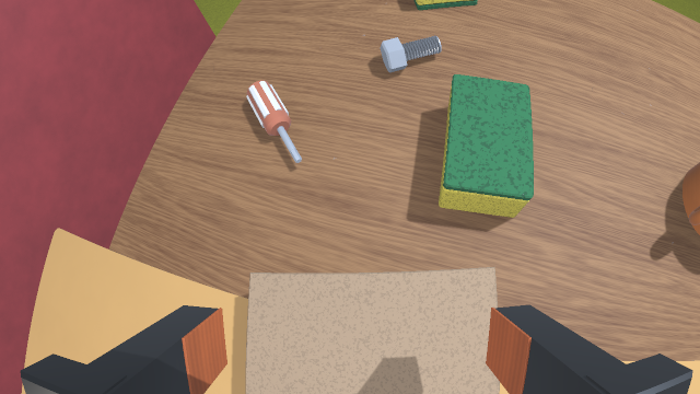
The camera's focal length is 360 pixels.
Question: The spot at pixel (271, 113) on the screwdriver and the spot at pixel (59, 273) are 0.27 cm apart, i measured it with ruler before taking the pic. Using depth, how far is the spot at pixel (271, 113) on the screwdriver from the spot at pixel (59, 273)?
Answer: Roughly 0.27 m. The 0.27 cm figure must have the wrong number or unit.

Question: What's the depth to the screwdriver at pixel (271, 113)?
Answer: Around 0.265 m.

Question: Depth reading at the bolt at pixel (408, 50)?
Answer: I'd estimate 0.274 m.

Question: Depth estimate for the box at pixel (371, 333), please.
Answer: Its depth is about 0.174 m.

